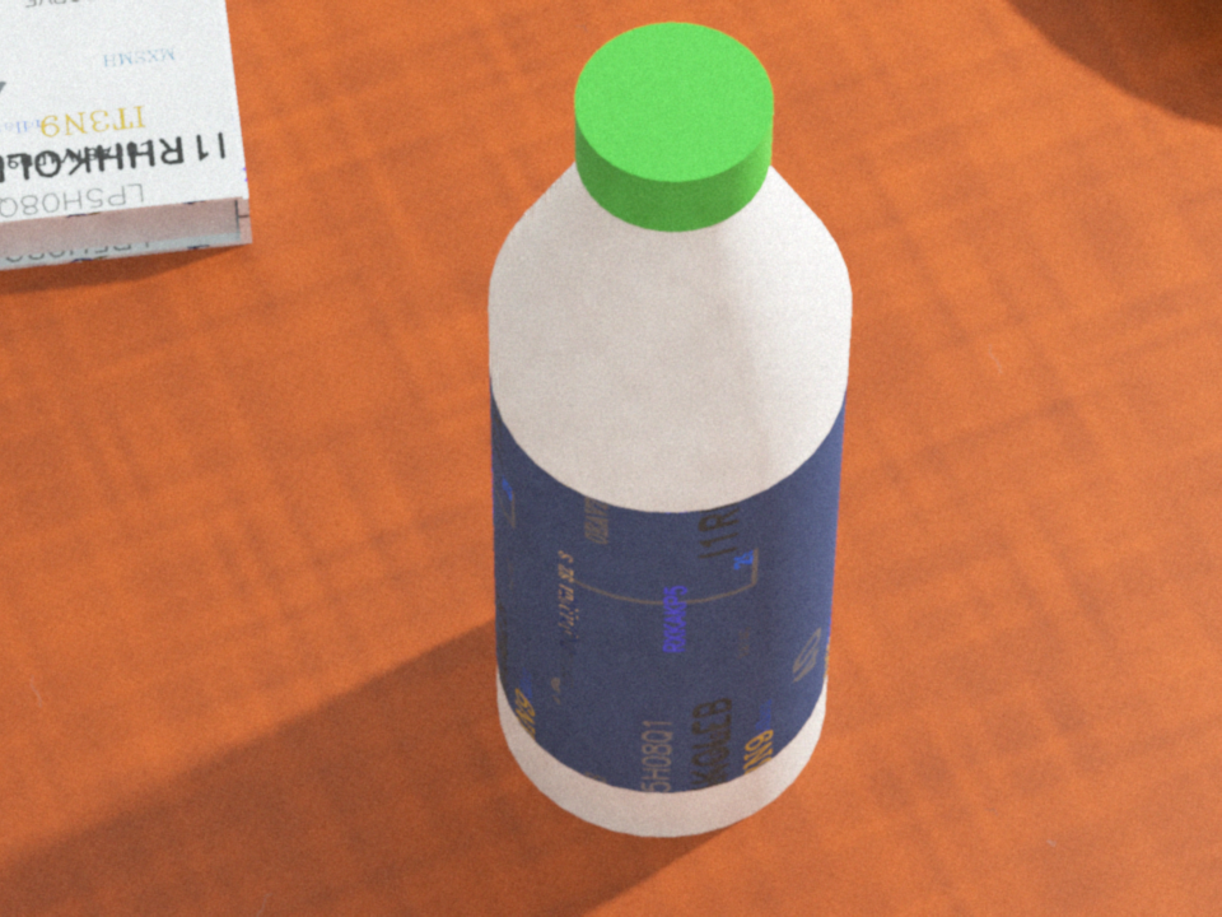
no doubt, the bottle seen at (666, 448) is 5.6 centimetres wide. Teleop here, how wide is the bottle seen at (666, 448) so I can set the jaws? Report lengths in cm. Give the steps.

Real size ≈ 5.6 cm (from the question)
There's nothing to calculate: the width is 5.6 cm.
